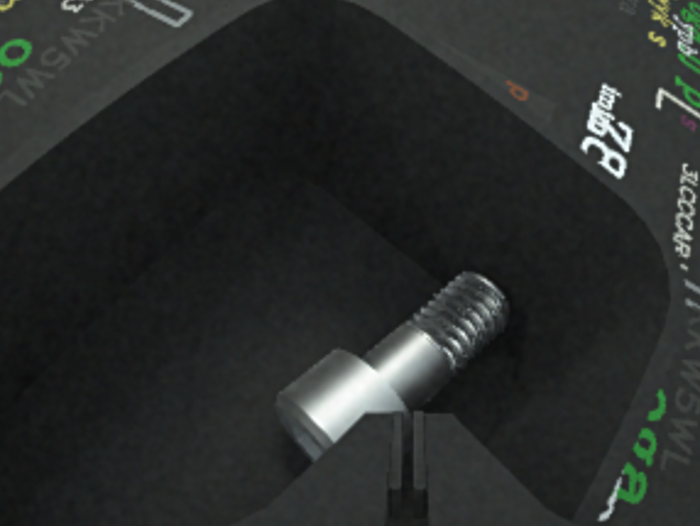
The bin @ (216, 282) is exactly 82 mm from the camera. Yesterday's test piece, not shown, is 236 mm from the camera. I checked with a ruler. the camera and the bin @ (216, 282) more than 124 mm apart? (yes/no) no
